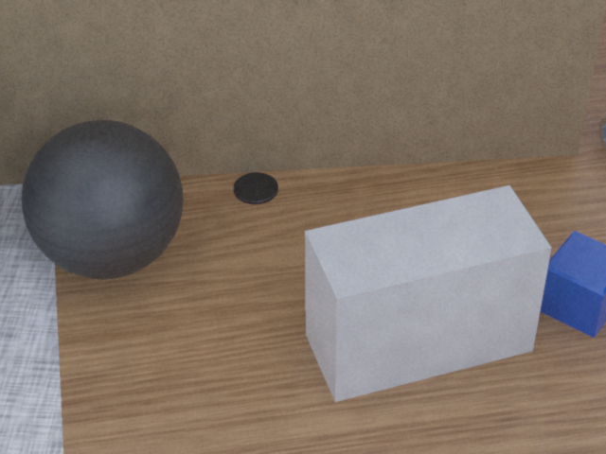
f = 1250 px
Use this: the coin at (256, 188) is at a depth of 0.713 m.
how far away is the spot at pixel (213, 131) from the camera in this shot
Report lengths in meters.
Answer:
About 0.705 m
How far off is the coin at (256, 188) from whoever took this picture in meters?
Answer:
0.713 m
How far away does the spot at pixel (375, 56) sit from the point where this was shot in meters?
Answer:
About 0.678 m
